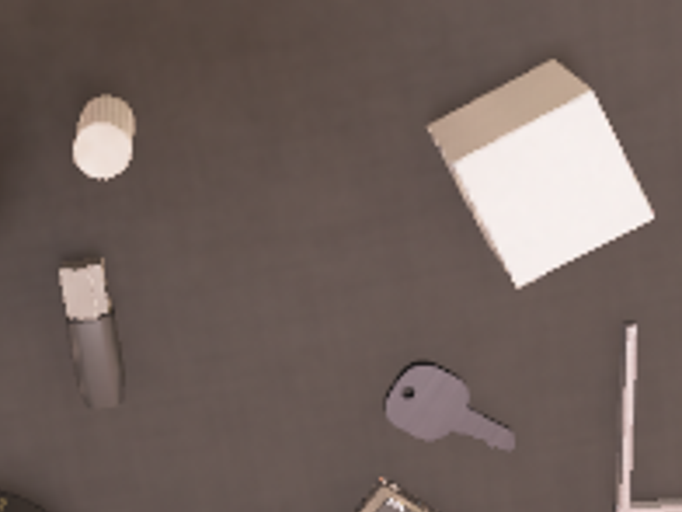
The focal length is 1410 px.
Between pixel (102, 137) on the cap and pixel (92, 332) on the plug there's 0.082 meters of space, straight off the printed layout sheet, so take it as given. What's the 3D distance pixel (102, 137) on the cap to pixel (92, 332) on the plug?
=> 0.082 meters
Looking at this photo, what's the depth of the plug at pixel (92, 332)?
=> Approximately 0.502 meters
